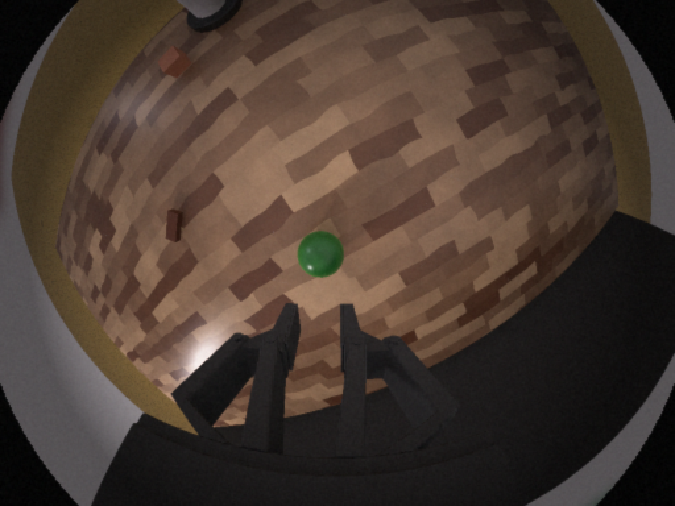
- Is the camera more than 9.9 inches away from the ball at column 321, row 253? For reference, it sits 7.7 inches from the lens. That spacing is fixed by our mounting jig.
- no
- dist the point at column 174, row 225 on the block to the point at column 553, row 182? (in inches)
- 19.9 inches
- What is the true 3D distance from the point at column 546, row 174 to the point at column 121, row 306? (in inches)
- 29.1 inches
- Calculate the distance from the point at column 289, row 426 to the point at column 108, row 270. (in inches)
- 18.7 inches
